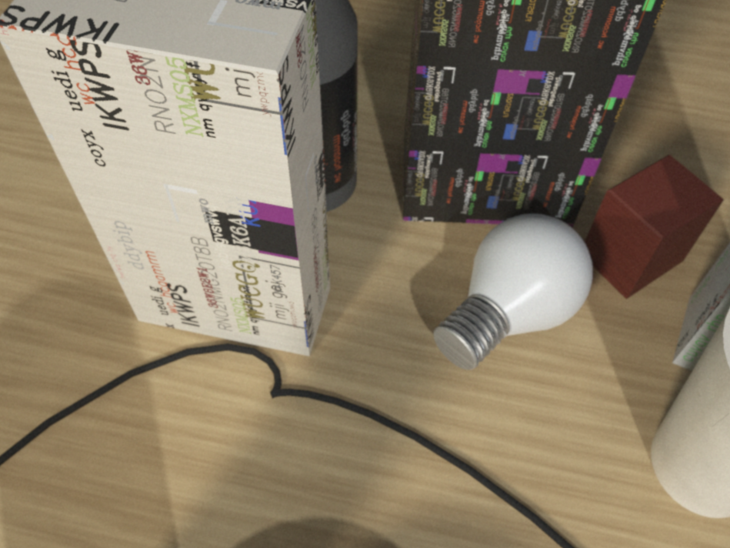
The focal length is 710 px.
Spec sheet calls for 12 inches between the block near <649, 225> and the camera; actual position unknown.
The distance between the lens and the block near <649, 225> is 13 inches.
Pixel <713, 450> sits 10 inches from the camera.
